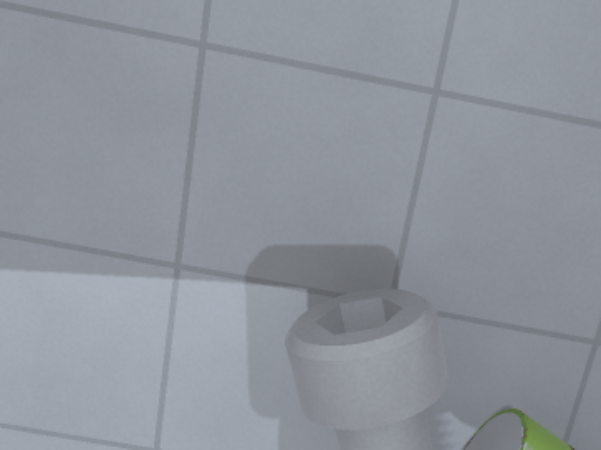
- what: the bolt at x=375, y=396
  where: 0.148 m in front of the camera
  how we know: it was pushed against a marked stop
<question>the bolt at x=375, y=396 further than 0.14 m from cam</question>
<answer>yes</answer>
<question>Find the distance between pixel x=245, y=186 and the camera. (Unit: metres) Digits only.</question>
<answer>0.176</answer>
